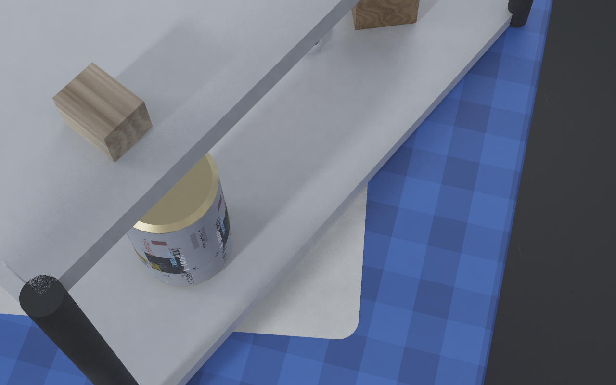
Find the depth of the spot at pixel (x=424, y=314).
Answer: It's roughly 68.5 centimeters from the lens.
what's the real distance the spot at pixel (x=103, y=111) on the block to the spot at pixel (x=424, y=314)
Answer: It's about 35 centimeters.
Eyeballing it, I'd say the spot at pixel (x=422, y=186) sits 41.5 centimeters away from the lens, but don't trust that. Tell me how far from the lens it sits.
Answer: Roughly 73.3 centimeters from the viewpoint.
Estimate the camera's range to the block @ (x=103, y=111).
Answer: Somewhere near 42 centimeters.
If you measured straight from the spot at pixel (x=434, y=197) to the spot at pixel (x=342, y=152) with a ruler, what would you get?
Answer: That's roughly 8.3 centimeters.
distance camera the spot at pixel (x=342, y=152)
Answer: Roughly 72.9 centimeters from the viewpoint.
